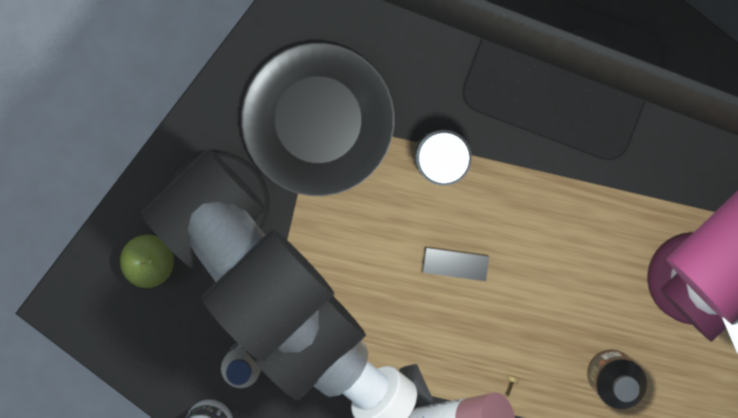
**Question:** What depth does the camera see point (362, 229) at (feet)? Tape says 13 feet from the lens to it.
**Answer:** The depth is 13 feet.

